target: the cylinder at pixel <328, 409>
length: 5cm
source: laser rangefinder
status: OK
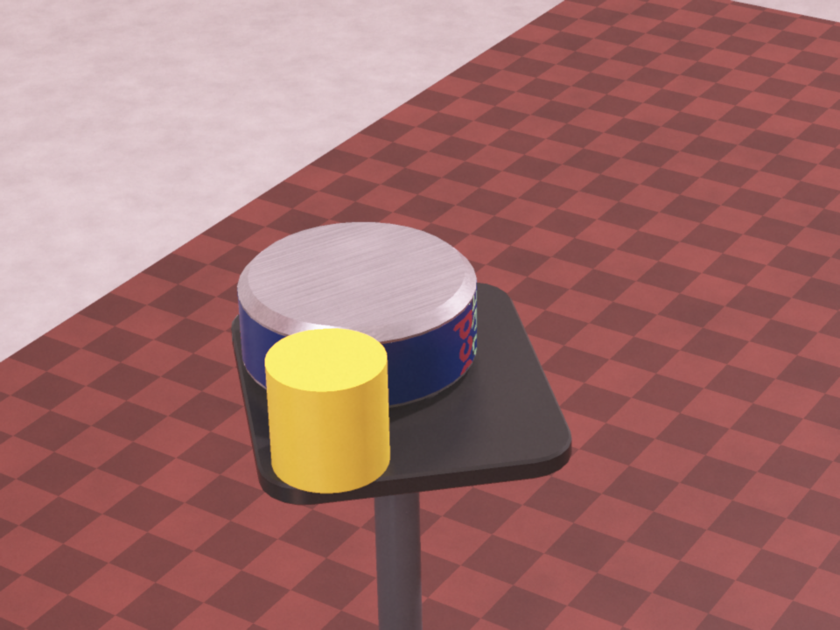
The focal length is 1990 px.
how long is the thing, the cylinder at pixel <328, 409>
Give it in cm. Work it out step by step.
True size = 5.0 cm, as given
There's nothing to calculate: the length is 5.0 cm.
